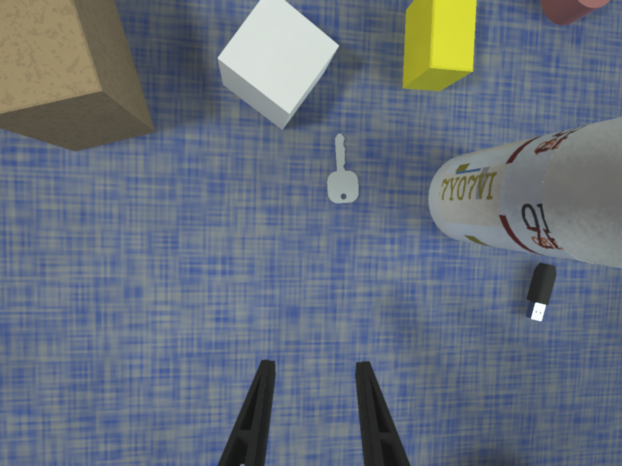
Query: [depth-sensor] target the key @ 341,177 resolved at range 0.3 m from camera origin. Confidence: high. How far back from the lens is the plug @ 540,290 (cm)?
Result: 32.1 cm
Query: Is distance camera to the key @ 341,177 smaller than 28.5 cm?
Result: no
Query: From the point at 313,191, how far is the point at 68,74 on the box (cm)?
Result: 17 cm
